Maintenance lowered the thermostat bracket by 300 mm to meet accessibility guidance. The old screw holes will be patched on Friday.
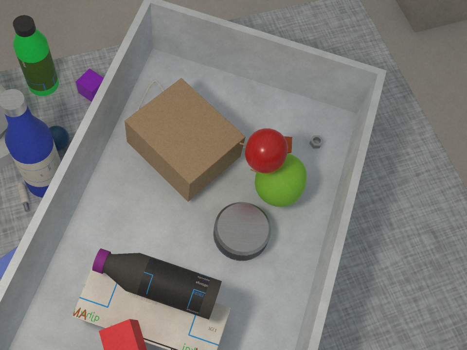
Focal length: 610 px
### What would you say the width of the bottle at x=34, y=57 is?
Something like 50 mm.

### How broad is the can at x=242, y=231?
About 84 mm across.

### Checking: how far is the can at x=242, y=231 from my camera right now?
Roughly 896 mm.

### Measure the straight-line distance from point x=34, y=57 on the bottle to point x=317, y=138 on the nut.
Somewhere around 467 mm.

